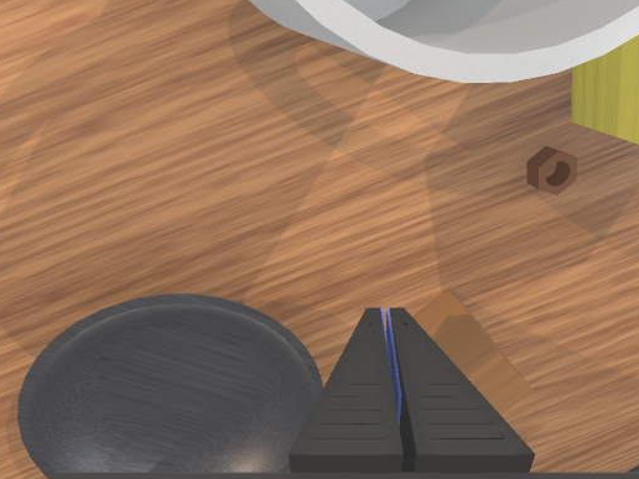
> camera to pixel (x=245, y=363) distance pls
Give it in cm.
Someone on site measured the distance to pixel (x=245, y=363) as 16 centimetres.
16
